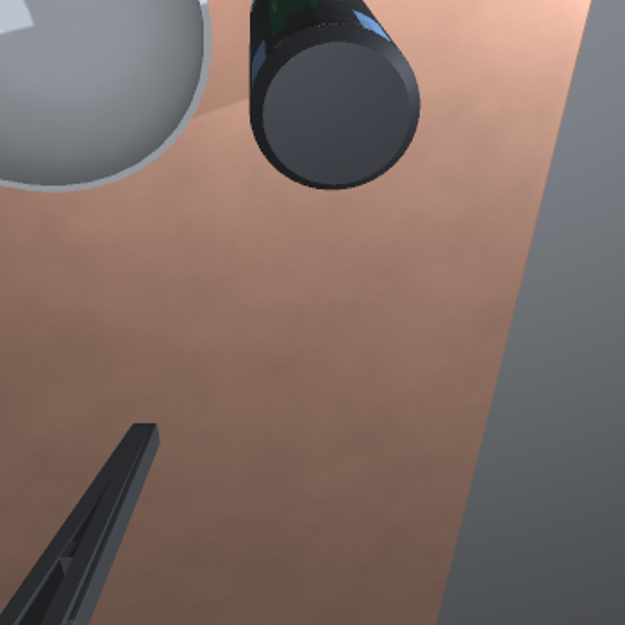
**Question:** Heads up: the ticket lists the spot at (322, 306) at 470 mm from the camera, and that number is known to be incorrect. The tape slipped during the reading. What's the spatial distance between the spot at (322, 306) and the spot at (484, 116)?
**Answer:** The direct distance between the spot at (322, 306) and the spot at (484, 116) works out to 147 mm.

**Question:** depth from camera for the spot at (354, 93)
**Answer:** The camera is separated from the spot at (354, 93) by 190 mm.

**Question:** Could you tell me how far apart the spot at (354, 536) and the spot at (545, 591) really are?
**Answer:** The direct distance between the spot at (354, 536) and the spot at (545, 591) works out to 2135 mm.

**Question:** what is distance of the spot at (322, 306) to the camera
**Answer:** The spot at (322, 306) has a depth from the camera of 402 mm.

